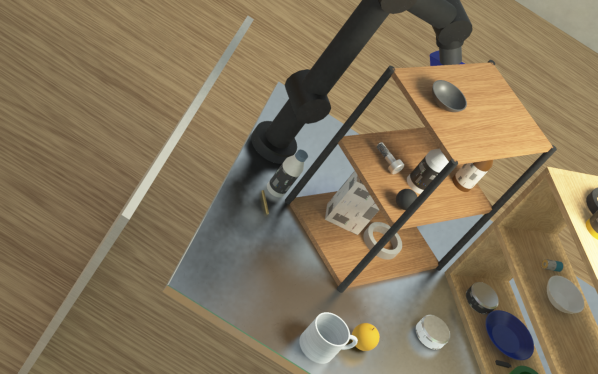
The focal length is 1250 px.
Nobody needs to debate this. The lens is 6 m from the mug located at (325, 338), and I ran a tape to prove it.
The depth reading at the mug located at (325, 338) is 6 m.
